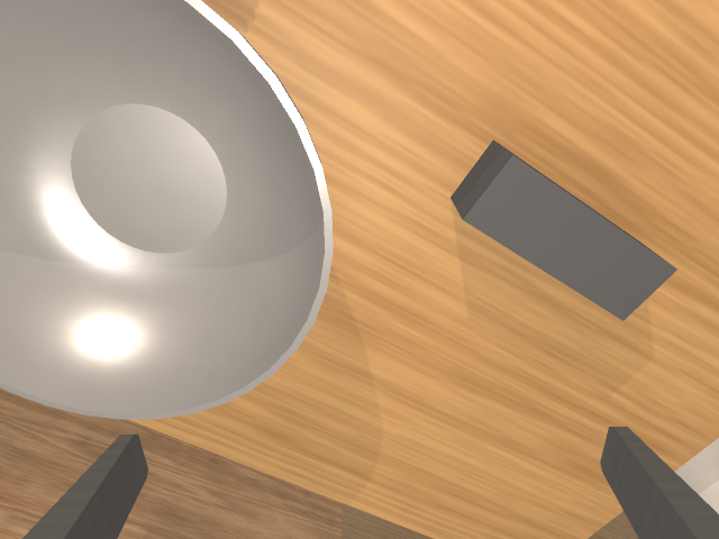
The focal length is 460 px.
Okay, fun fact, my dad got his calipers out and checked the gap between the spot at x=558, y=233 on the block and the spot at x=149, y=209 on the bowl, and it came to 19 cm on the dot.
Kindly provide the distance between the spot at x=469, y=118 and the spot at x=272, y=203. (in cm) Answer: 10 cm
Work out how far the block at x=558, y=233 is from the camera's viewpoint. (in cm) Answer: 20 cm
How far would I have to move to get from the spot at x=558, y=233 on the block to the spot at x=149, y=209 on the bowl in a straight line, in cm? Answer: 19 cm
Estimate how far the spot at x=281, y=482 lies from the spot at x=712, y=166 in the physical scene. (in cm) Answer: 71 cm
